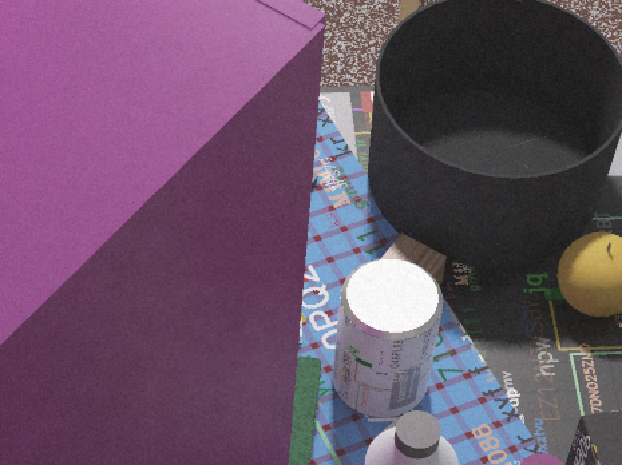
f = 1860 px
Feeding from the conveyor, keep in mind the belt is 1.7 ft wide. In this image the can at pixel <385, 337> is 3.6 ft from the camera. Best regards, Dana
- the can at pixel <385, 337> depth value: 3.6 ft.
